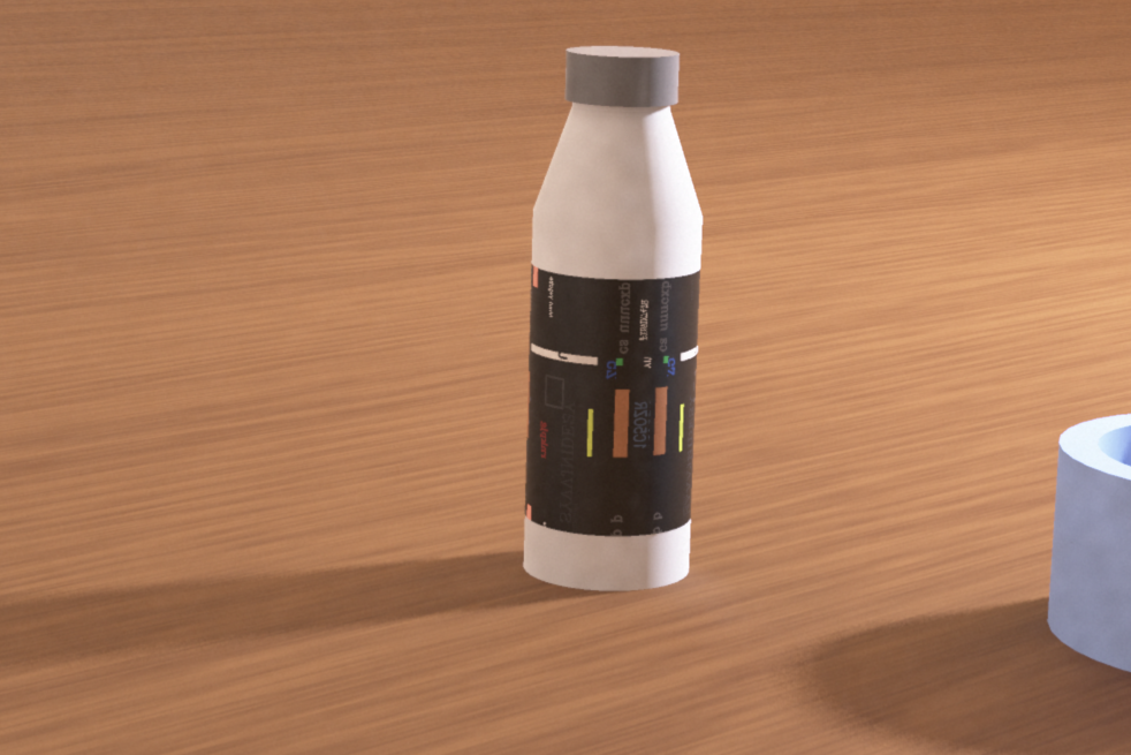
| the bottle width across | 0.04 m. |
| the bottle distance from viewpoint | 0.71 m. |
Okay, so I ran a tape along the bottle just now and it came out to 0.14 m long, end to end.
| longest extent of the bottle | 0.14 m. |
